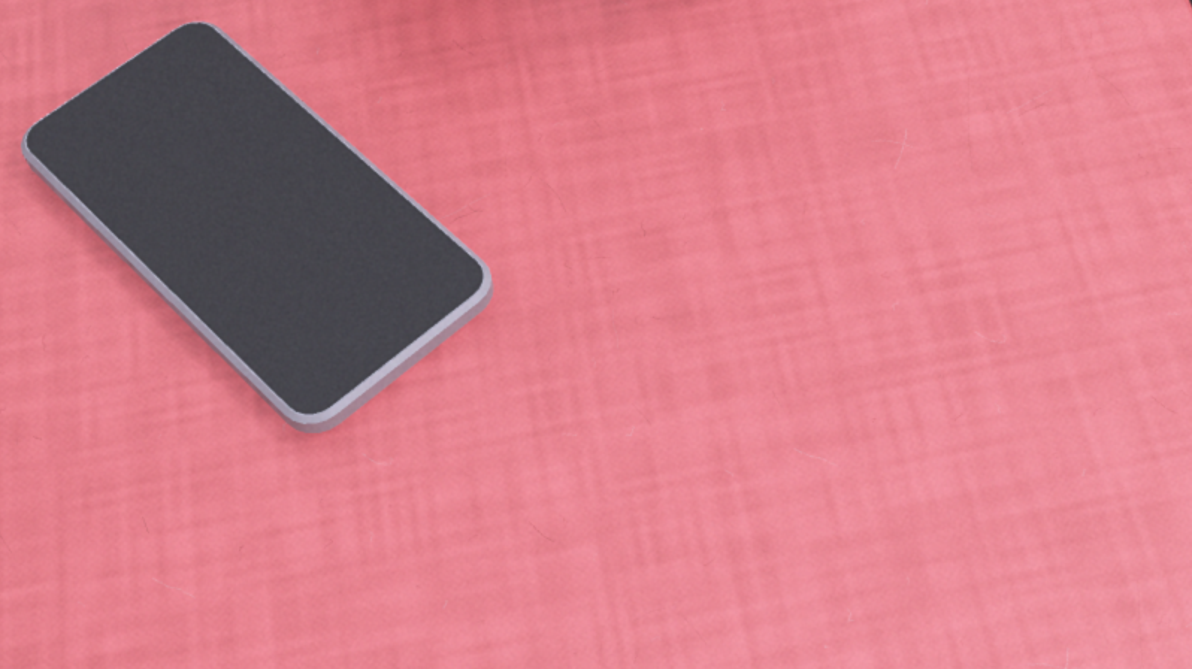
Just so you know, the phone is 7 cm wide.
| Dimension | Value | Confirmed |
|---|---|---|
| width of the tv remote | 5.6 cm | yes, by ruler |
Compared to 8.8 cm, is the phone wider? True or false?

false

